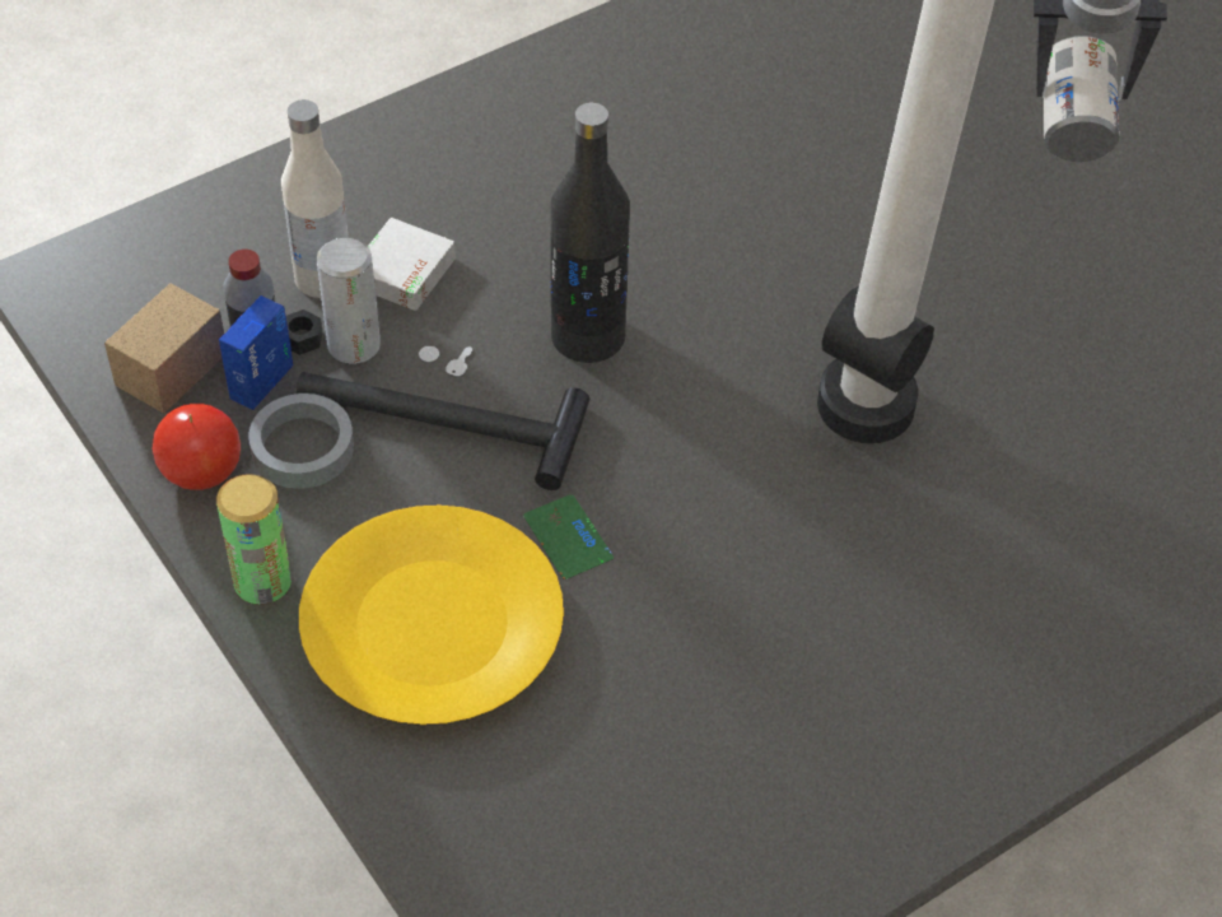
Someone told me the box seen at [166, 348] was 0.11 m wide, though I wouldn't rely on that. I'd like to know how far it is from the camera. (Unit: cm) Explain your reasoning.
True size: about 12.0 cm
Endpoints: (122, 389), (210, 306)
Size in pixels = sqrt((210 - 122)^2 + (389 - 306)^2) = 121 px
Focal length: about 2140 px
Distance from the camera = focal length * true size / size in pixels = 2140 * 12.0 / 121 = 212.2 cm
